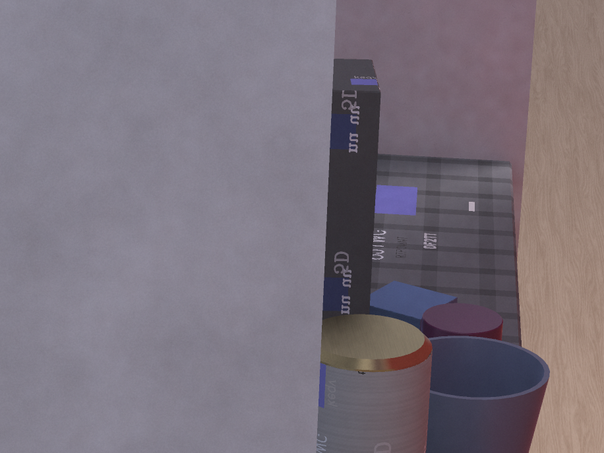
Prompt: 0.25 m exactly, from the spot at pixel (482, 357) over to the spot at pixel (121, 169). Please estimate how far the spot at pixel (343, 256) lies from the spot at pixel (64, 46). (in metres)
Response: 0.271 m

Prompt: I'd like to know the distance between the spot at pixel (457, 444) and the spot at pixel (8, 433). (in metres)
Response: 0.203 m

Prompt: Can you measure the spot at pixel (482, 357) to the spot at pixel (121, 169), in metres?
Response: 0.25 m

